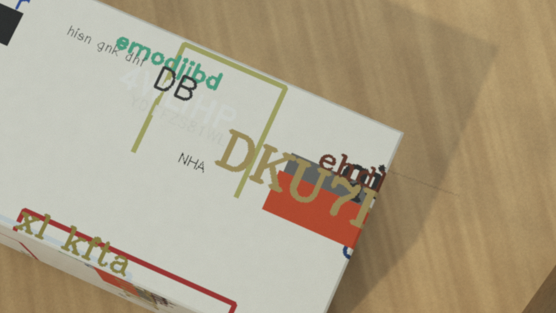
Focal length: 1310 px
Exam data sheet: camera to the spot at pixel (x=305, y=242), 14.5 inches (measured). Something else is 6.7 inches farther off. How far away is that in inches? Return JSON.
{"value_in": 21.2}
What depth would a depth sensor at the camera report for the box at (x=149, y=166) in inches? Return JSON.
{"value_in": 14.6}
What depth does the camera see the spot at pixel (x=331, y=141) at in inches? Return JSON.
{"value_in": 14.8}
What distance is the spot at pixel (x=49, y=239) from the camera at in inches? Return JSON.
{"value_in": 14.4}
